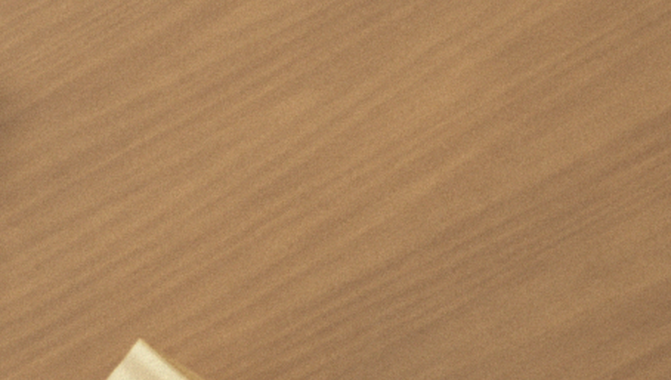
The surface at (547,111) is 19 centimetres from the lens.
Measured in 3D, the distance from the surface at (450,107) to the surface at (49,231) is 10.4 centimetres.
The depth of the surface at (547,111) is 19 centimetres.
